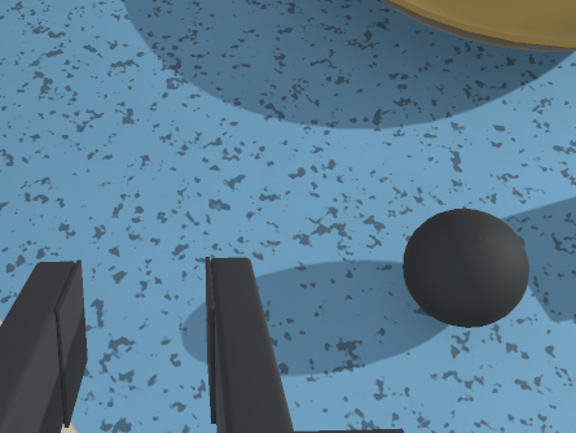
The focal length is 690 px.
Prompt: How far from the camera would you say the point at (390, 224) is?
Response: 0.223 m

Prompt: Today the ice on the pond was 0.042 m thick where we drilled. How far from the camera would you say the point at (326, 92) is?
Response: 0.251 m

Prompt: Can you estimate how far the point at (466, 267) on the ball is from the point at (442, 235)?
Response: 0.011 m

